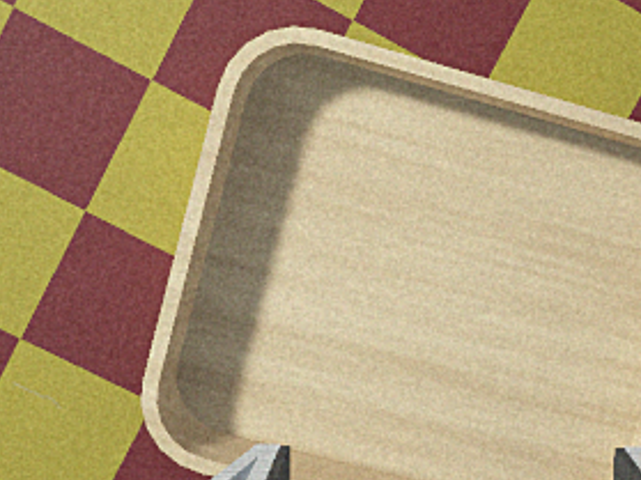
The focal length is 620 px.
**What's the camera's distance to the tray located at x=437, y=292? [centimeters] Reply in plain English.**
It's about 16.7cm away.

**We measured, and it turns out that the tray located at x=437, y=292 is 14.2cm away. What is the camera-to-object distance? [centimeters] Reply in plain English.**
The camera is 14.2cm from the tray located at x=437, y=292.

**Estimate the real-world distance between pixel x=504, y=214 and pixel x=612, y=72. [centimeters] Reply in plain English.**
Straight line: 4.2cm.

